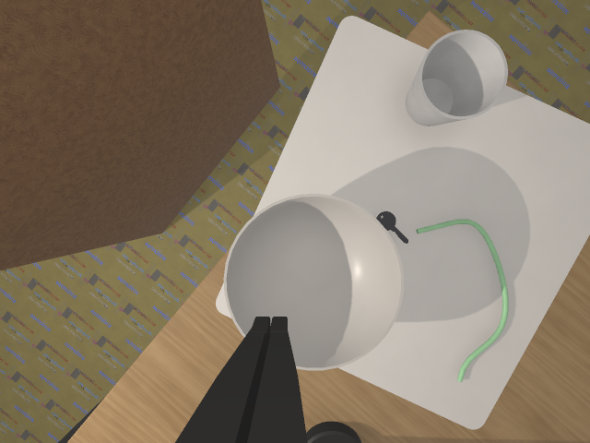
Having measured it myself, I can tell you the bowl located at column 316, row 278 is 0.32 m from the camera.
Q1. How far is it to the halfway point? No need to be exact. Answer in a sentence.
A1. That would be 0.16 m.

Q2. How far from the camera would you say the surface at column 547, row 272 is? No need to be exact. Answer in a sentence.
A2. The camera sees the surface at column 547, row 272 at a depth of 0.31 m.

